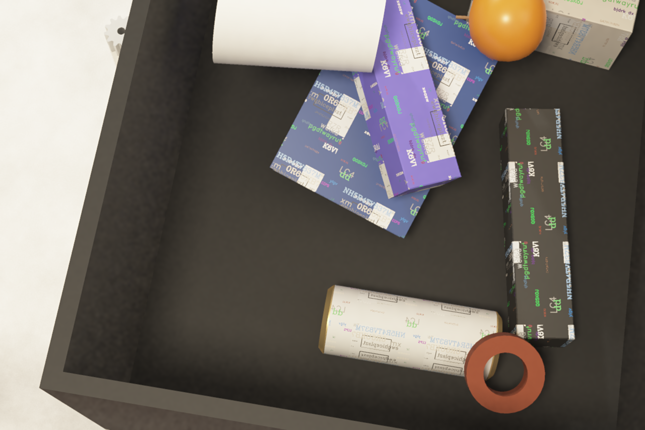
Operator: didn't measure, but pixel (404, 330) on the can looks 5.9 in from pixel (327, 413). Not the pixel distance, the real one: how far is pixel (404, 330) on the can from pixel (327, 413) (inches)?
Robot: 3.7
